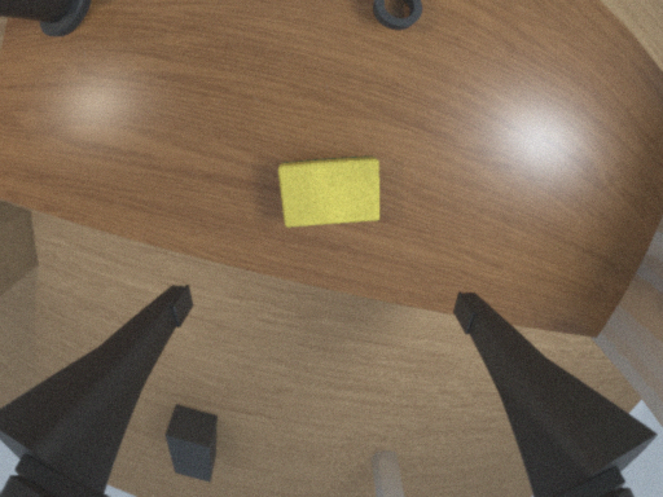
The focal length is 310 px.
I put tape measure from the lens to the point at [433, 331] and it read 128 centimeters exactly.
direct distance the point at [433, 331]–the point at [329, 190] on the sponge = 114.2 centimeters
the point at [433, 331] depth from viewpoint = 128 centimeters
